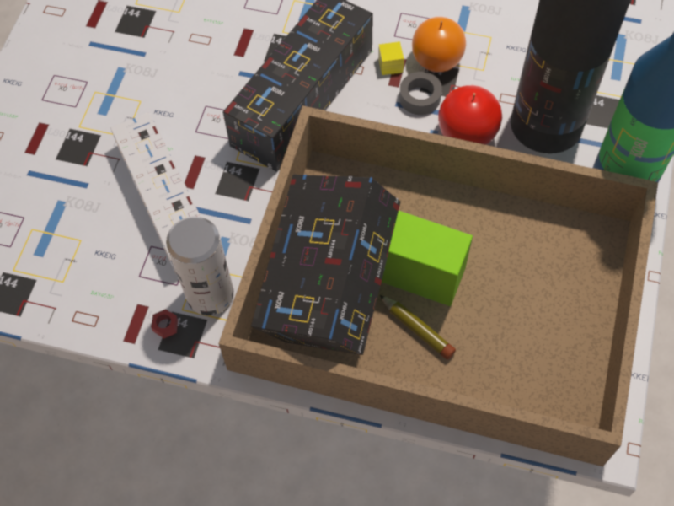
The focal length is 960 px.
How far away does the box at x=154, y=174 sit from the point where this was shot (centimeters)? About 109 cm.
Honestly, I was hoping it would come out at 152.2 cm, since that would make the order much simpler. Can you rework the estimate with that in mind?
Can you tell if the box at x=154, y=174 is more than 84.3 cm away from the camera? Yep.
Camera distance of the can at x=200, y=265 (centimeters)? About 94 cm.
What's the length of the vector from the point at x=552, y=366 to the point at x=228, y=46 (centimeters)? About 57 cm.
